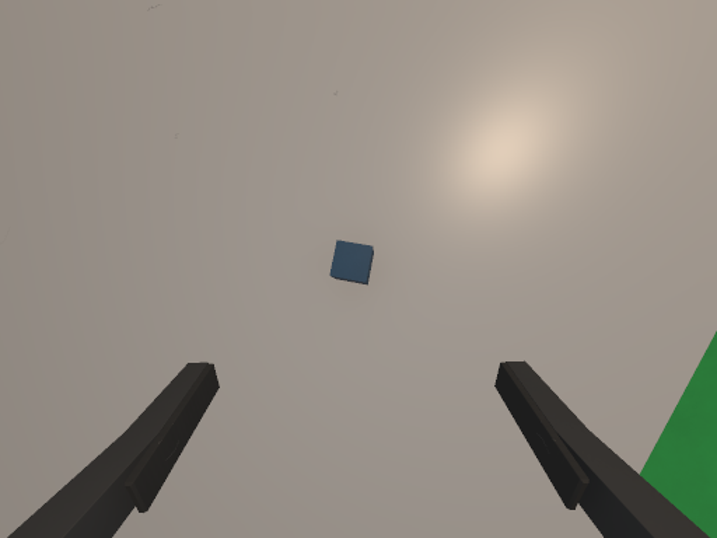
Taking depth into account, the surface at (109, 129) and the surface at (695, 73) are 34.2 cm apart.
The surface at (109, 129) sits 17.8 cm from the camera.
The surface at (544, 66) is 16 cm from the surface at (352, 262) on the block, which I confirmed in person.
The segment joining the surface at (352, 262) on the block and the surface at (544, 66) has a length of 16 cm.
